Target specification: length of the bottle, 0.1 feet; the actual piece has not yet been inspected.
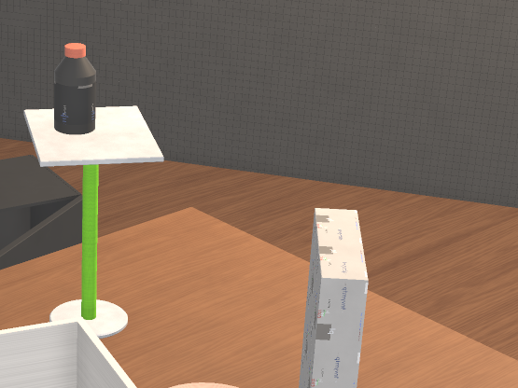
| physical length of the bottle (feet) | 0.4 |
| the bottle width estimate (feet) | 0.2 |
